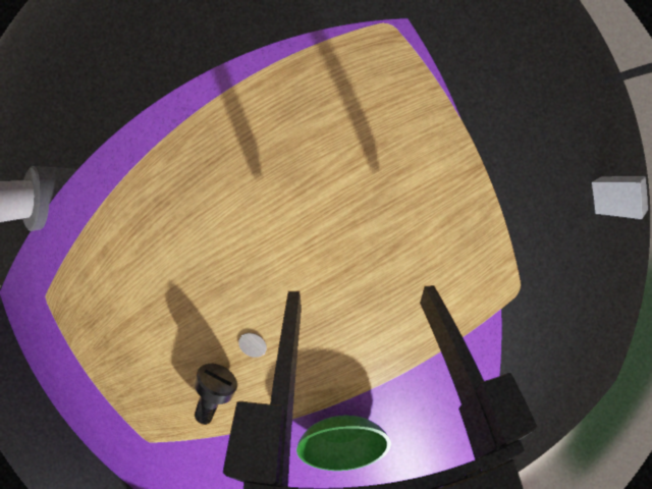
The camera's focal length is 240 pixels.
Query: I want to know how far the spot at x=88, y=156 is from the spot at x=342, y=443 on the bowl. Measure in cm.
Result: I get 173.6 cm.
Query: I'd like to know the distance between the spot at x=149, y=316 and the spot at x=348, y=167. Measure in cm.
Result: Straight line: 22.4 cm.
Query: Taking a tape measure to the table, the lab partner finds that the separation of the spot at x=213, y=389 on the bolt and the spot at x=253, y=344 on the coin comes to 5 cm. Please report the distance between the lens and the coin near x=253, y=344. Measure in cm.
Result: Depth: 17.2 cm.
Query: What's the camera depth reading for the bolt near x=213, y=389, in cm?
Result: It's 14.6 cm away.
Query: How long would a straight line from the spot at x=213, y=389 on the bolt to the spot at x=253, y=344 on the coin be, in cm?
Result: Straight line: 5 cm.
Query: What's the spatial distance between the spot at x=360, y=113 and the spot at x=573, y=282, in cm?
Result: I get 186.5 cm.
